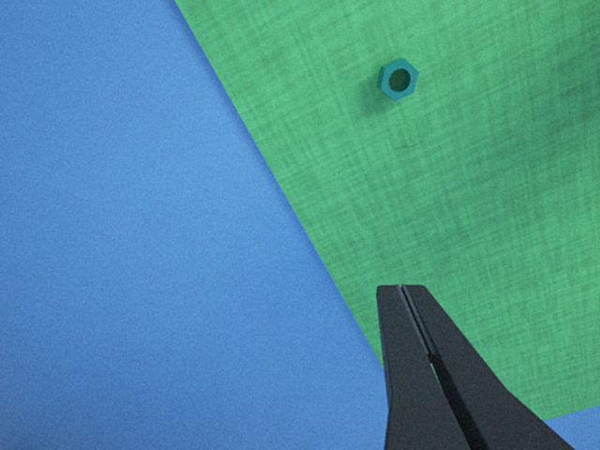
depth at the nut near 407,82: 19.5 cm
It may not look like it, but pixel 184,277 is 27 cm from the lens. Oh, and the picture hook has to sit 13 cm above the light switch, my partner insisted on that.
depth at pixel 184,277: 27 cm
